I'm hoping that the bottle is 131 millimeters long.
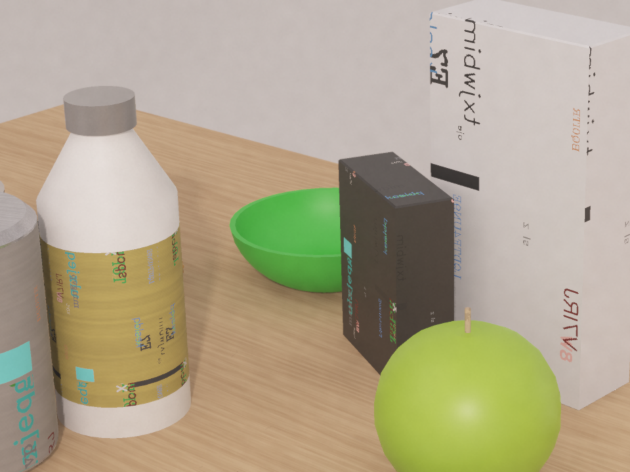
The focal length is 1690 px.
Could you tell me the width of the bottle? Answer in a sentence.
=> The width across the bottle works out to 59 millimeters.
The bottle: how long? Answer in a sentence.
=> The span of the bottle along its longest direction is 154 millimeters.
